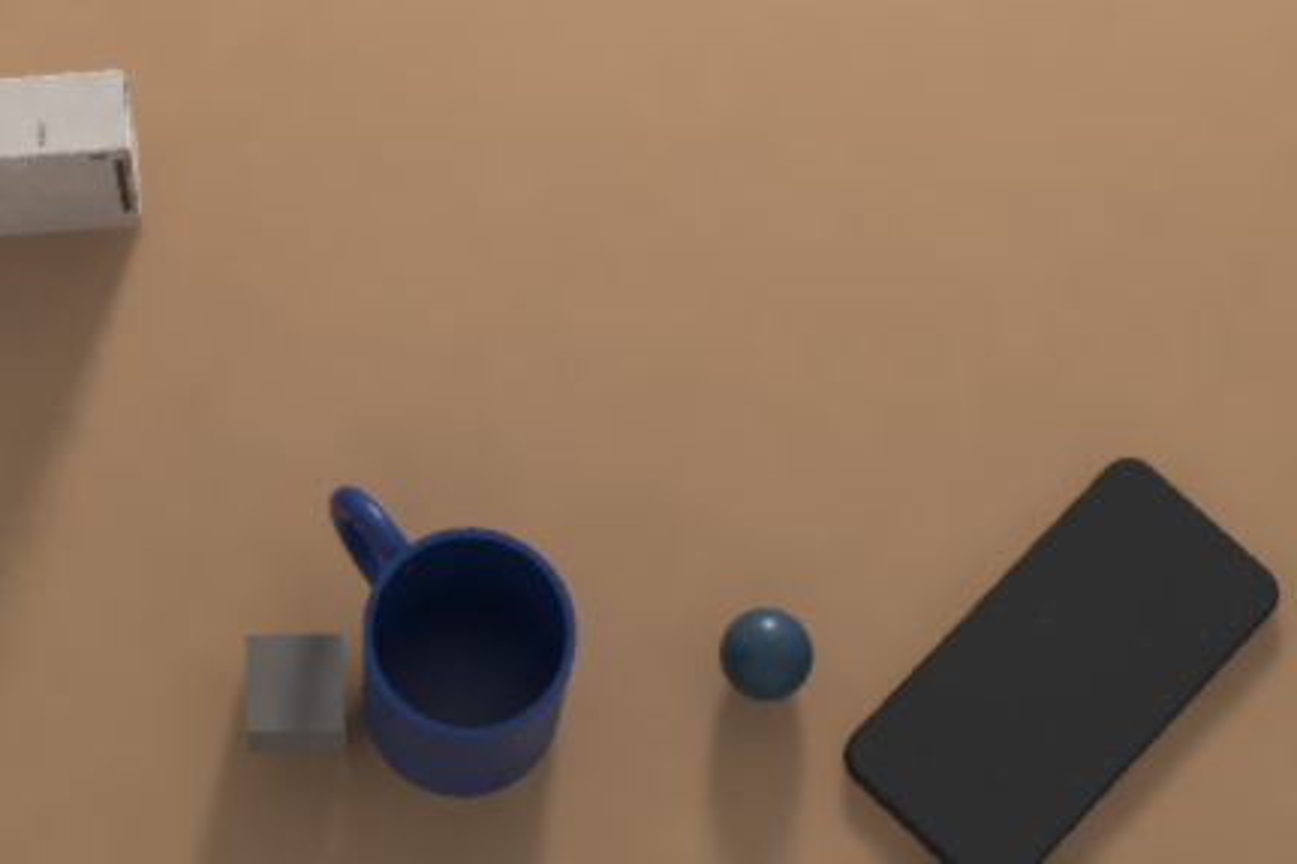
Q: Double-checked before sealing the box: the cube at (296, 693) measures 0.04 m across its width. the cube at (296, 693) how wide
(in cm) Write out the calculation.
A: Real size = 4.0 cm (as stated)
So the width is 4.0 cm.
